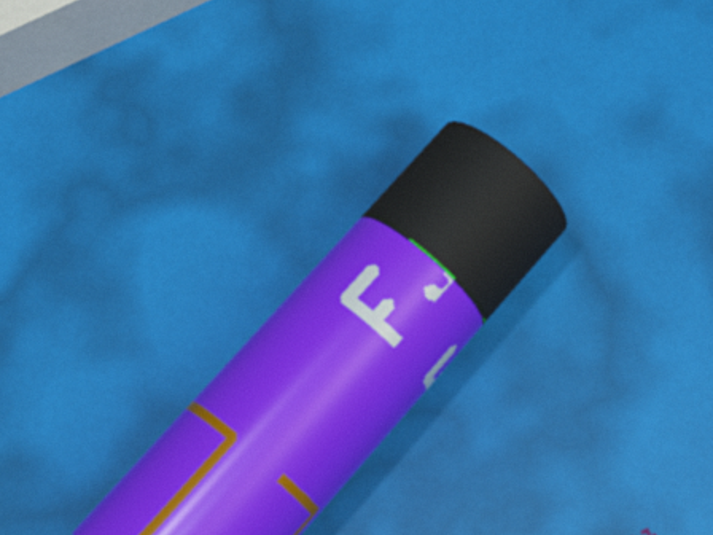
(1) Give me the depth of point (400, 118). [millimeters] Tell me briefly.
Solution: 239 mm, roughly.
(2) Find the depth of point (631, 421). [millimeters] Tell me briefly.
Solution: Close to 217 mm.
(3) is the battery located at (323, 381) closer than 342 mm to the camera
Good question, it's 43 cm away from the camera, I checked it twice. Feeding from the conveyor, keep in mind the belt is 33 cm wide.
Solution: Nope
